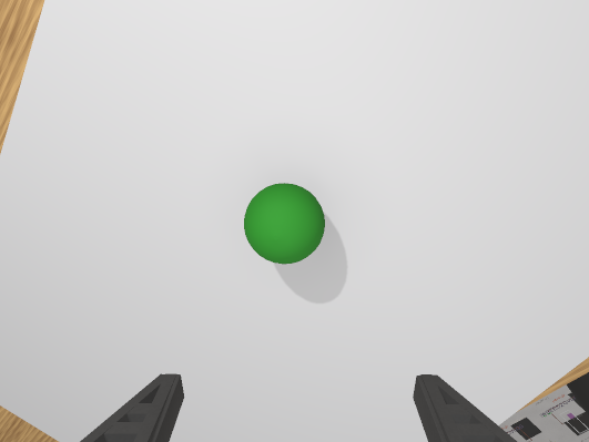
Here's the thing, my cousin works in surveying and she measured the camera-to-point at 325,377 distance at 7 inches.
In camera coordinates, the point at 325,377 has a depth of 7 inches.
